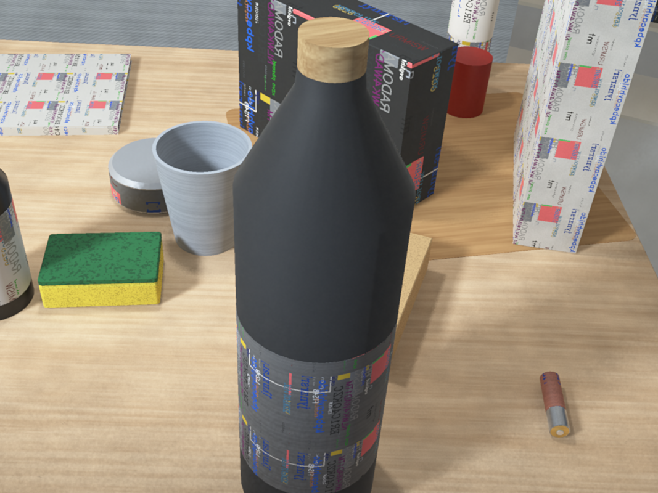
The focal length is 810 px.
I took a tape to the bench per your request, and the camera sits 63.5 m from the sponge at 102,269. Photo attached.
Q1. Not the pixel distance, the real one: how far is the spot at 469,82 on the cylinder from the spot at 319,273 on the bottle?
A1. 57 centimeters.

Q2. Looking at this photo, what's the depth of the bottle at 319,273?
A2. 36.7 centimeters.

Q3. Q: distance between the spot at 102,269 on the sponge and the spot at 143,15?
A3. 76.1 centimeters.

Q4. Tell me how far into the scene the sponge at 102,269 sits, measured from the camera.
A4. Roughly 63.5 centimeters. The 63.5 m figure must have the wrong number or unit.

